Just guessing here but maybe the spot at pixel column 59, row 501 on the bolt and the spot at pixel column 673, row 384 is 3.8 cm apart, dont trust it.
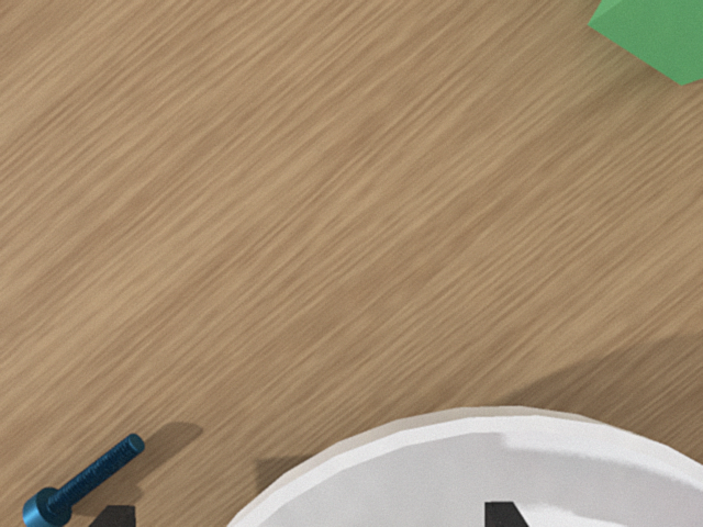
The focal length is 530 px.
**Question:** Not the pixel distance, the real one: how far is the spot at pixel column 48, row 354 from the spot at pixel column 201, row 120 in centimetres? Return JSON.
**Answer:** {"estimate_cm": 7.4}

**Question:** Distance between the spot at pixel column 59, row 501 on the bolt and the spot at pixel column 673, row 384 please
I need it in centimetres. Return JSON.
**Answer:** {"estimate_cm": 16.9}

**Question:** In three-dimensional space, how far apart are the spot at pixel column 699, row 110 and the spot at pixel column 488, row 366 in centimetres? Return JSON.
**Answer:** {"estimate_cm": 8.9}

